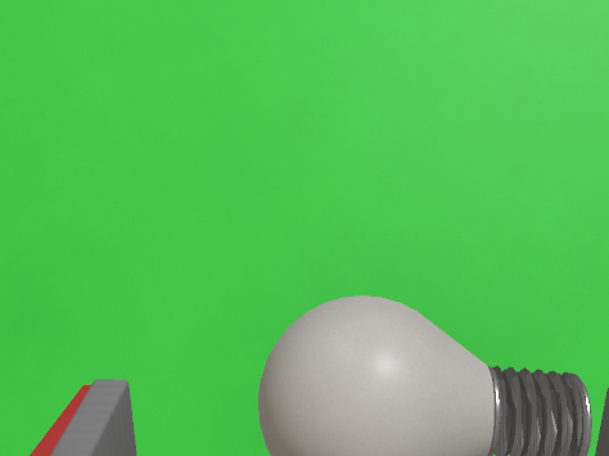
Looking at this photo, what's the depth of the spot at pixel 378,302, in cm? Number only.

17.8

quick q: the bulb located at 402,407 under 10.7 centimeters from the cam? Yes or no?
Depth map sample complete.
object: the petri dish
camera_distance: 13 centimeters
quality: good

No.

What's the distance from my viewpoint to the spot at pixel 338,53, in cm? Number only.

23.9

